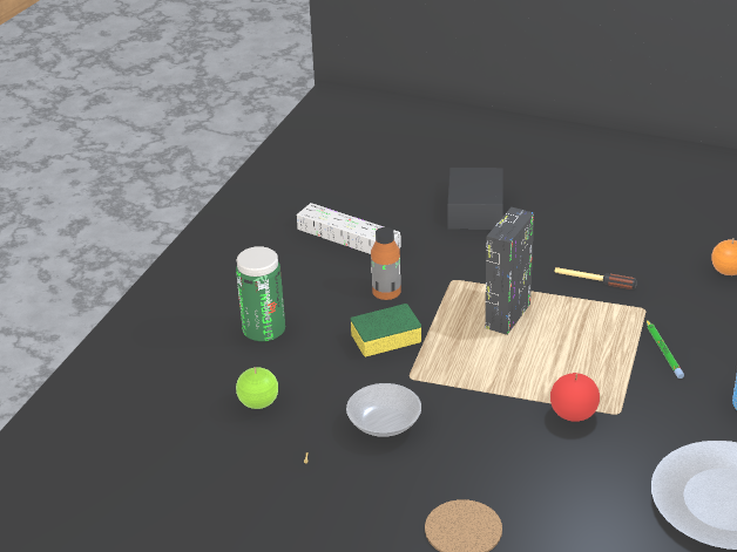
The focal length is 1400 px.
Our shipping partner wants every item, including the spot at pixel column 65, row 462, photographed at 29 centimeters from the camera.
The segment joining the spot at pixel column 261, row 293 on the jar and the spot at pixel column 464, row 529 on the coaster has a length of 52 centimeters.
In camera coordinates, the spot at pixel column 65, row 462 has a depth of 202 centimeters.
